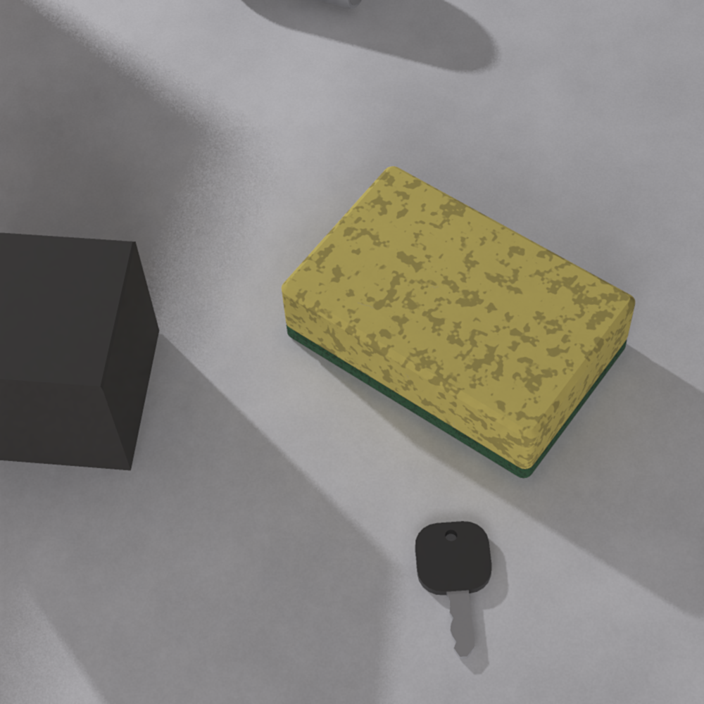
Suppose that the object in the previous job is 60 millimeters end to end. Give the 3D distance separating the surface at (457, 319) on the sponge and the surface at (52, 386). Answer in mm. Estimated: 135 millimeters.
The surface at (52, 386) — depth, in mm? Depth: 470 millimeters.
